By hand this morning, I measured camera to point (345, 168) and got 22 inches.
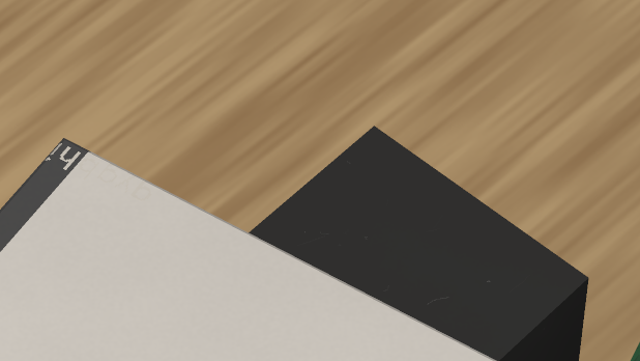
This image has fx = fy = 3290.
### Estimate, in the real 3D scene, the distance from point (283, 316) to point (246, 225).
4.3 inches.

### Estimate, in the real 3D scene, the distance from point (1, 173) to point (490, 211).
3.9 inches.

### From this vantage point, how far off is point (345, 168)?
22 inches.

